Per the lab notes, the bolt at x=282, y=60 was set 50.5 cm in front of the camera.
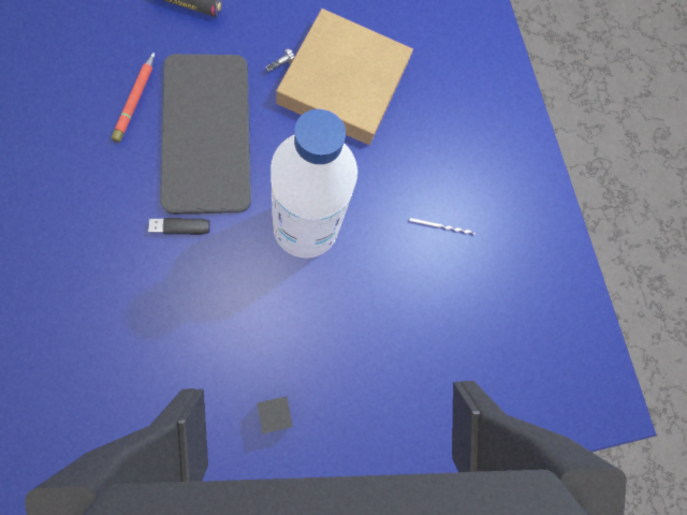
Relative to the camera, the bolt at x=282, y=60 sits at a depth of 50.5 cm.
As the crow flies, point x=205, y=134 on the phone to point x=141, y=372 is 22.1 cm.
